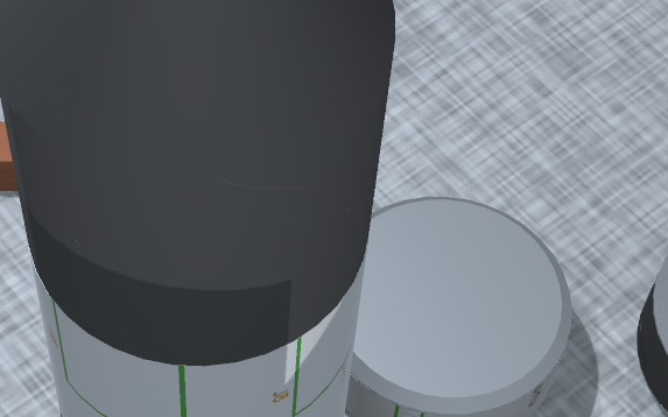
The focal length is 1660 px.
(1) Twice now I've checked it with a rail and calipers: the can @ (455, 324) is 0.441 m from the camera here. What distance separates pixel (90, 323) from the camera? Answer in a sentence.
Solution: Along the camera's viewing axis, pixel (90, 323) is 0.32 m out.
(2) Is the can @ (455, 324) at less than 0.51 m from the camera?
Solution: Yes.
